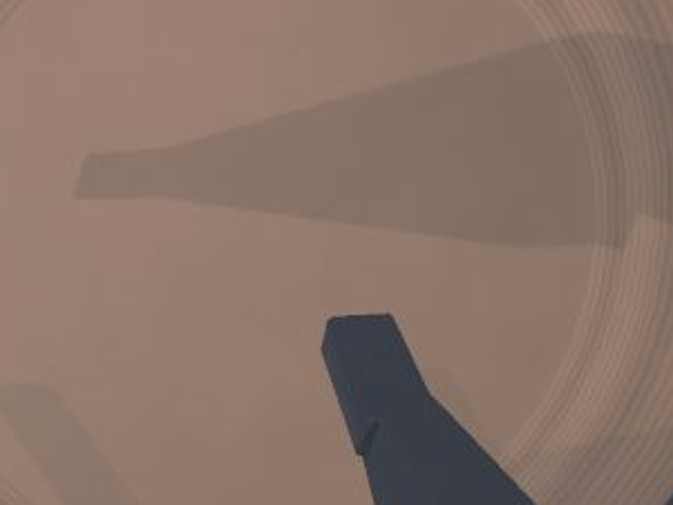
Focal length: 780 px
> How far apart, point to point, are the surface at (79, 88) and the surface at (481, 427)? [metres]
~0.121 m.
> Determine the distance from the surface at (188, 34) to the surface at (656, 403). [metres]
~0.147 m.
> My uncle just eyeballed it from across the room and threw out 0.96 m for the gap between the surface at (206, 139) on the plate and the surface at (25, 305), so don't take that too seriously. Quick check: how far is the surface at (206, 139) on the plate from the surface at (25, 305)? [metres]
~0.049 m.
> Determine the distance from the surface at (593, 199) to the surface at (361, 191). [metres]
~0.059 m.
